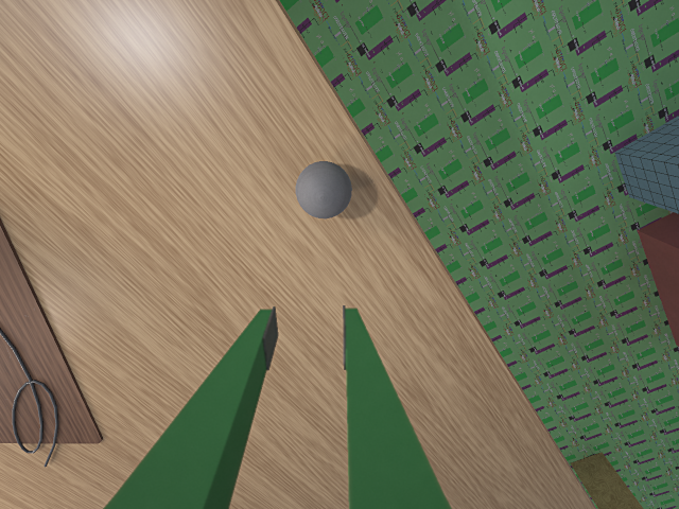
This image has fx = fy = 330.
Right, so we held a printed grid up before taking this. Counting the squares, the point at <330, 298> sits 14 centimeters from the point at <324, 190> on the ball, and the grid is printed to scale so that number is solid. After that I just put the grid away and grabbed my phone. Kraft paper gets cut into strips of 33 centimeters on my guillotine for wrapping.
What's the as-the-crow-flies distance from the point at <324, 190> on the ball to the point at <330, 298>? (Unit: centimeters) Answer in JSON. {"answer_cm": 14}
